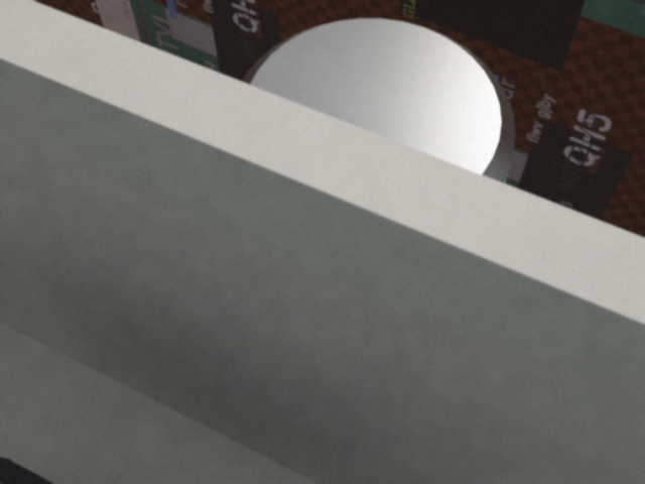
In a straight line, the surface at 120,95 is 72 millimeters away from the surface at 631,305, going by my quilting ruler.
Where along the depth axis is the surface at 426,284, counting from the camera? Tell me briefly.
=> 115 millimeters.
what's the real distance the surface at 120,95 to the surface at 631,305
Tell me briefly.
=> The stated value is 72 millimeters.
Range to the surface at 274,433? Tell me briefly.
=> It's 215 millimeters away.
